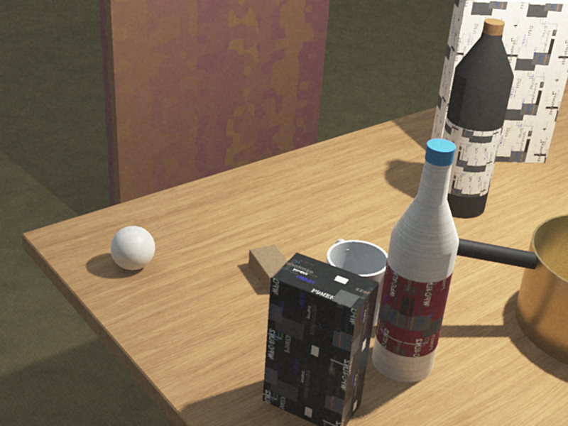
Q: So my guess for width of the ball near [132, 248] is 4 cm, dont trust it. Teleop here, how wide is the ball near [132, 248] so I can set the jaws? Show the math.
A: Distance ≈ 113.0 cm
Edge pixels: (110, 247), (154, 247)
Size in the image = 154 − 110 = 44 px
Focal length ≈ 830 px
Real size = distance × size in the image ÷ focal length = 113.0 × 44 ÷ 830 = 6.0 cm
